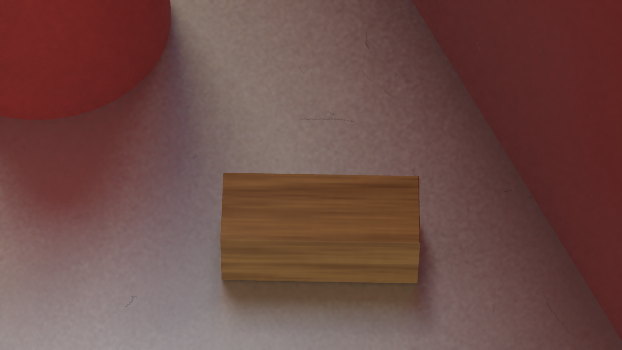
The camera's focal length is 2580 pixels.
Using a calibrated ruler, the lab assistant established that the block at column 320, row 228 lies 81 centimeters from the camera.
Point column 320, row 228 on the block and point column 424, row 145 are 7 centimeters apart.
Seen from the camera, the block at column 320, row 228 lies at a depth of 81 centimeters.
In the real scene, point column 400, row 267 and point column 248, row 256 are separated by 5 centimeters, point to point.
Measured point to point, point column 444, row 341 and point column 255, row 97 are 12 centimeters apart.
